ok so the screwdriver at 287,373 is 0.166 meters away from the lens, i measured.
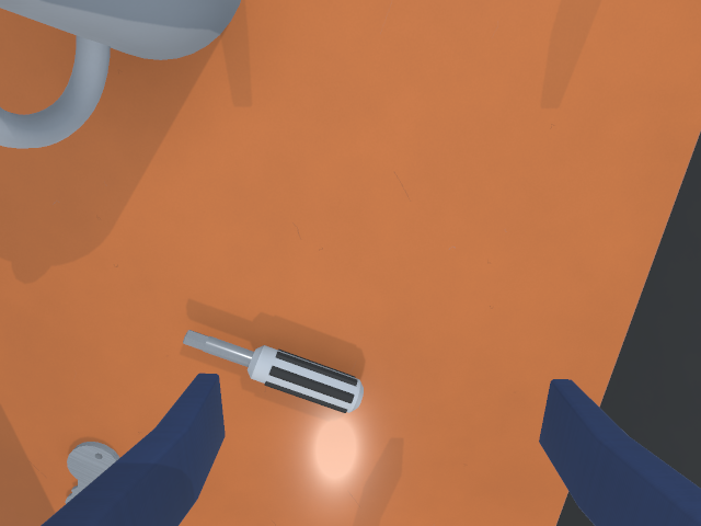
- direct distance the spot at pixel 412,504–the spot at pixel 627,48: 0.222 meters.
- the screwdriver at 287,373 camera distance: 0.166 meters.
